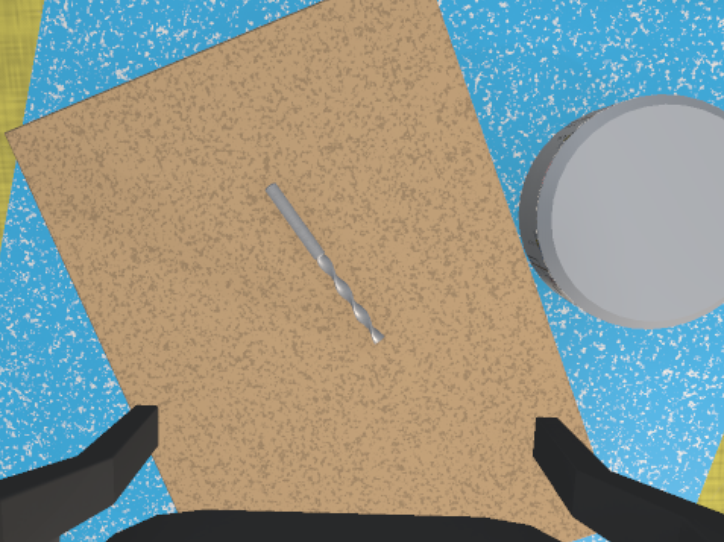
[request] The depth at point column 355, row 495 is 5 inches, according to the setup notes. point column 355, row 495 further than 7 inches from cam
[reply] Nope
